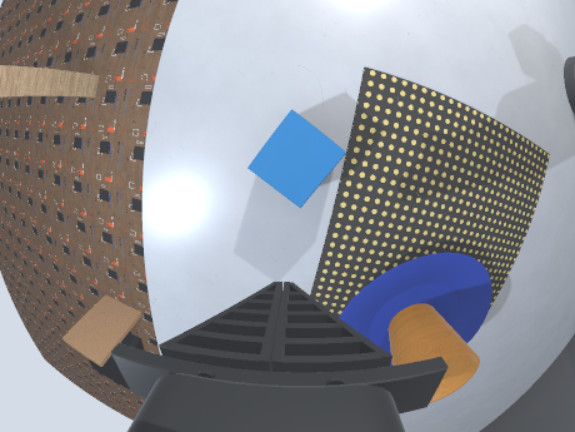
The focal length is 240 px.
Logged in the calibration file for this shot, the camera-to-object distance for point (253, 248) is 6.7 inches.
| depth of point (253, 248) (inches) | 6.7 |
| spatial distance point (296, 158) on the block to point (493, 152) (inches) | 5.8 |
